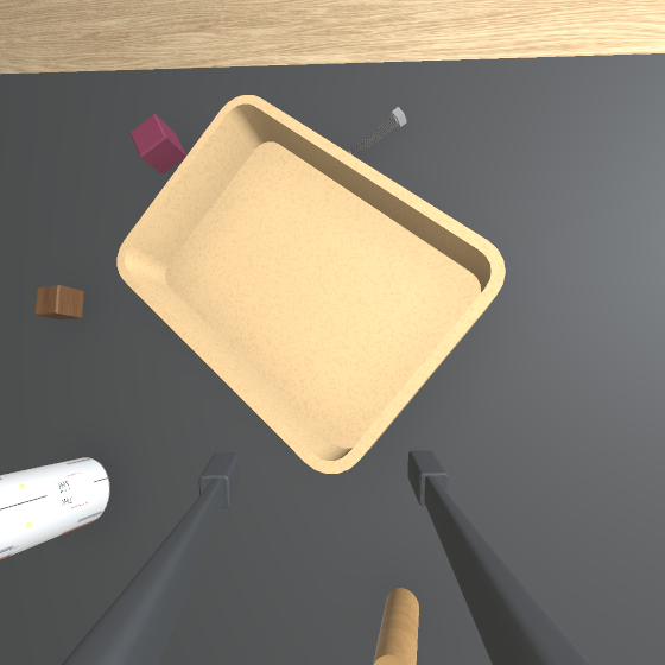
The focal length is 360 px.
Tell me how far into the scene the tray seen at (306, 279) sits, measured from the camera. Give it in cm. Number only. 27.6
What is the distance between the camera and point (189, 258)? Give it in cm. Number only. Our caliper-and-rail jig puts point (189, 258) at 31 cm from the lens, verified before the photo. 31
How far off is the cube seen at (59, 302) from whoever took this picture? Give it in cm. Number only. 31.5
